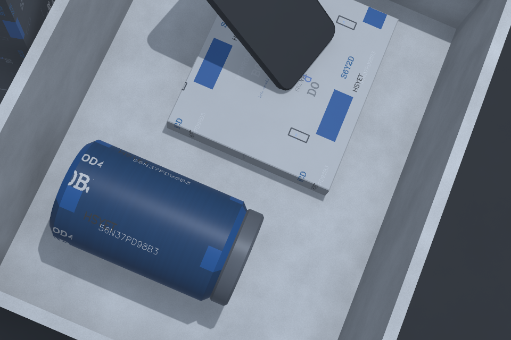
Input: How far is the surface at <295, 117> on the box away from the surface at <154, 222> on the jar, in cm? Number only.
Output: 16.9
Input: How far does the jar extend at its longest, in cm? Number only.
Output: 15.1
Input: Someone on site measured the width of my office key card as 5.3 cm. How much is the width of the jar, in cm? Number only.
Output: 8.4
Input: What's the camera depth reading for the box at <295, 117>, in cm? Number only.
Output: 72.6
